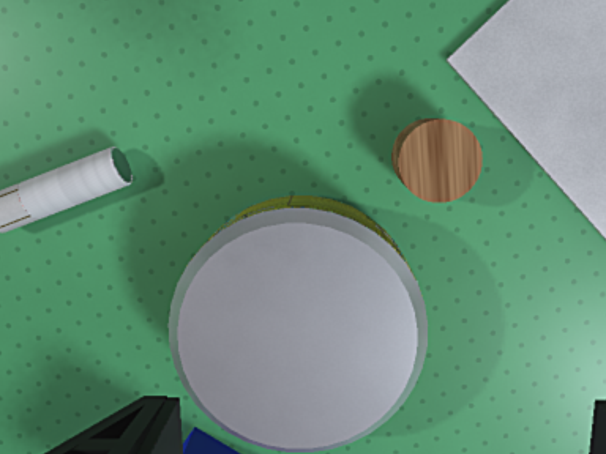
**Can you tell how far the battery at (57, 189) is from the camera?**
20.1 centimeters

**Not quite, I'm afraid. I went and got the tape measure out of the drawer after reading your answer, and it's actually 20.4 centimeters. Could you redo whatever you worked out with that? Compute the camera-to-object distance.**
20.4 centimeters

